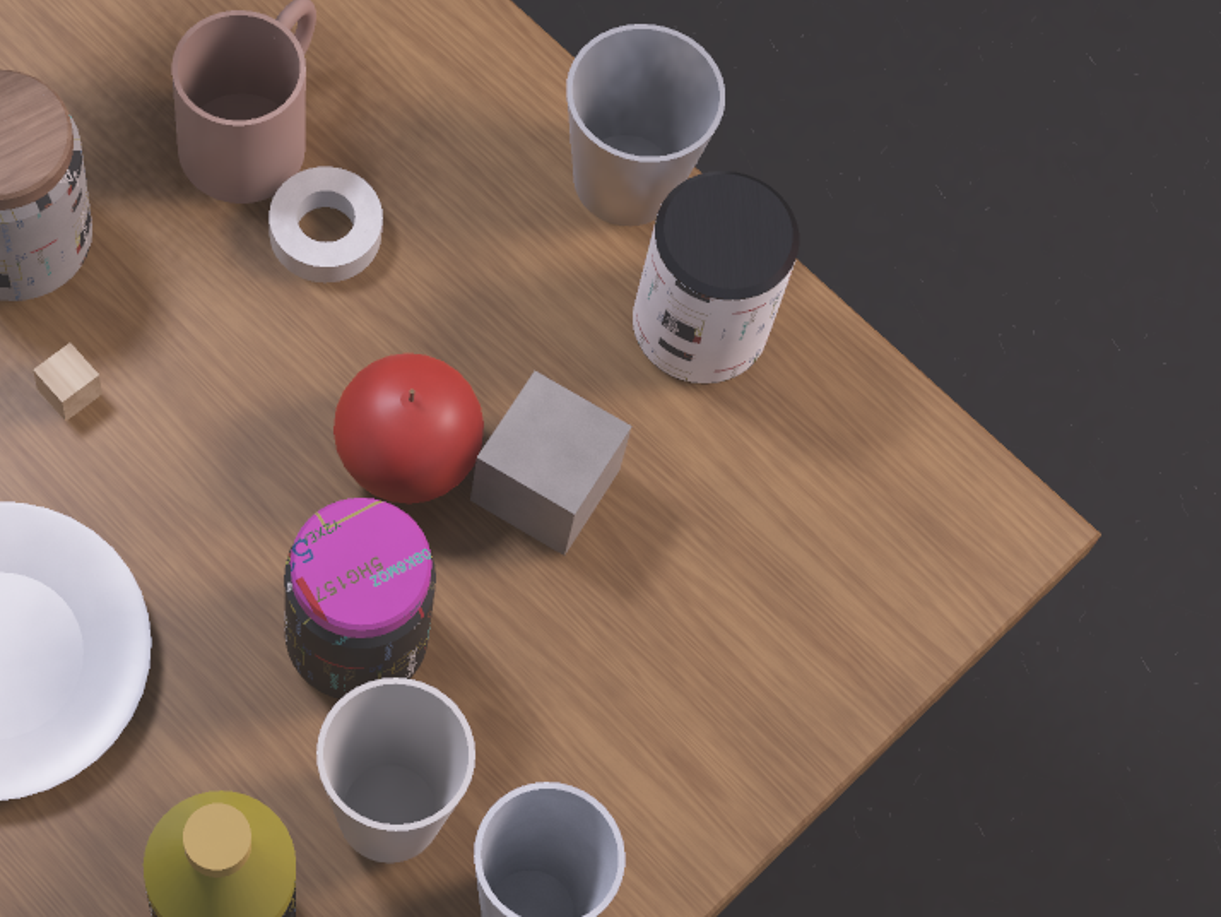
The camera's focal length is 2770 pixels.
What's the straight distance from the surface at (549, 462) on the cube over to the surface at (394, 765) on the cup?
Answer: Around 0.17 m, point to point.
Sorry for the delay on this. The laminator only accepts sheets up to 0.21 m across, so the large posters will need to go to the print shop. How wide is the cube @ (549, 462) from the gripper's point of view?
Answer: Approximately 0.06 m.
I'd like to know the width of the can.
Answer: Approximately 0.07 m.
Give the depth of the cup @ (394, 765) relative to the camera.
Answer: Estimated at 1.4 m.
